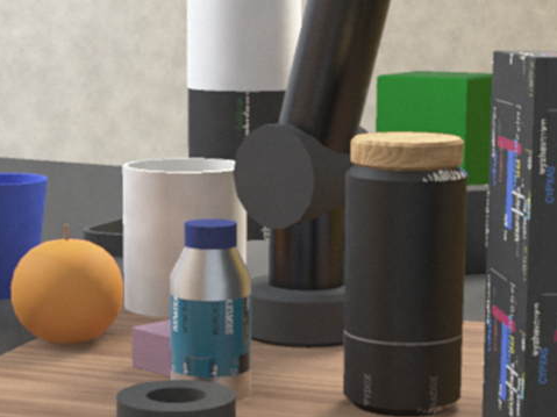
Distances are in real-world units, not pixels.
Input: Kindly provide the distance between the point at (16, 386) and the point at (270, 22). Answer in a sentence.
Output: Between the point at (16, 386) and the point at (270, 22), the distance is 38.8 cm.
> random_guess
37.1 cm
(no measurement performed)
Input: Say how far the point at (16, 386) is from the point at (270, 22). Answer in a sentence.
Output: A string stretched from the point at (16, 386) to the point at (270, 22) would measure 38.8 cm.
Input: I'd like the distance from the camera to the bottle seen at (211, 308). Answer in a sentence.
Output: The z-distance from the camera to the bottle seen at (211, 308) is 83.4 cm.
